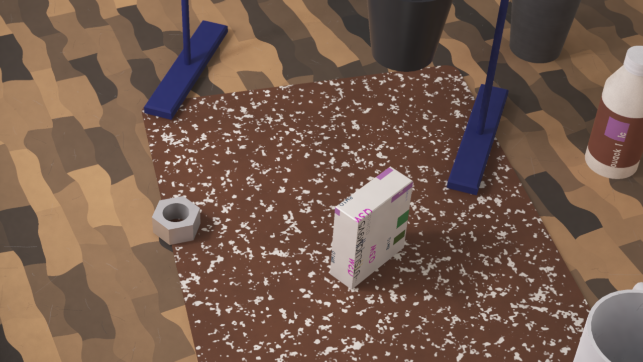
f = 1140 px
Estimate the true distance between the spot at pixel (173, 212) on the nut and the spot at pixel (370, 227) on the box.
197 mm
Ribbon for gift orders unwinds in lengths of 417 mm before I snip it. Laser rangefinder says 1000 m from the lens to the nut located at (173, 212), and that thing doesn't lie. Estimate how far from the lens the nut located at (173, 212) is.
1000 m can't be right. It looks like about 1050 mm.
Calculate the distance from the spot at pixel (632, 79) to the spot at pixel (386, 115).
254 mm
